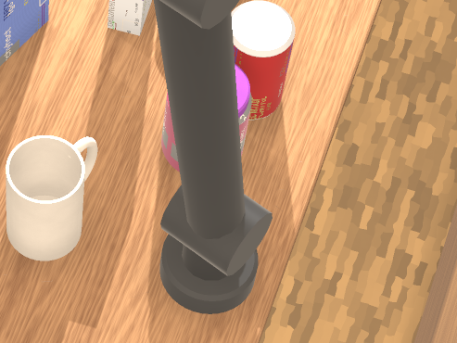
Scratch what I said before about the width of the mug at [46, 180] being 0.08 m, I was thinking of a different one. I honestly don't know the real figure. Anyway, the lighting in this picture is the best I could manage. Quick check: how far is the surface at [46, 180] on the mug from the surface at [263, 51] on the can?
approx. 0.24 m
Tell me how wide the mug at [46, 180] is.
approx. 0.07 m
